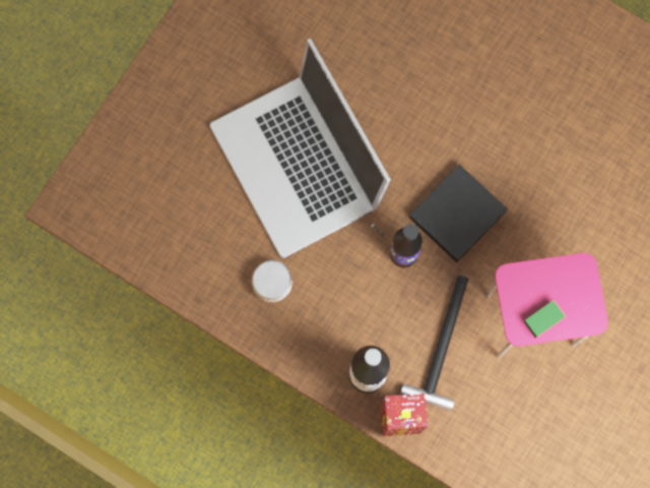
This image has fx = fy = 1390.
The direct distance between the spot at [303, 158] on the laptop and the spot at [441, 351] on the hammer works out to 0.51 metres.
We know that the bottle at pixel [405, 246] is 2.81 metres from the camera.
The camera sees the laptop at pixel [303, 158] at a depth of 3.01 metres.
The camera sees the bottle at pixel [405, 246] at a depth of 2.81 metres.
